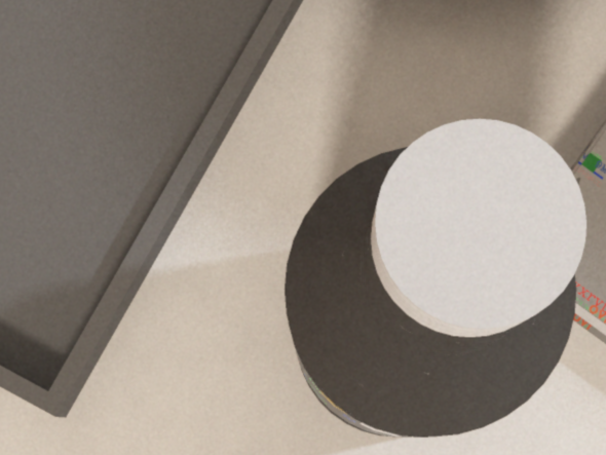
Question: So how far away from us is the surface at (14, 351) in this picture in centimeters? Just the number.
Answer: 43

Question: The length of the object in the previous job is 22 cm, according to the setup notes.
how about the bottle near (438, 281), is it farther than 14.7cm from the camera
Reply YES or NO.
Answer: YES

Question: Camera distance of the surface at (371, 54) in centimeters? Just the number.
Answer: 44.5

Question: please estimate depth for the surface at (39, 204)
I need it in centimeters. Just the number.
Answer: 43.6

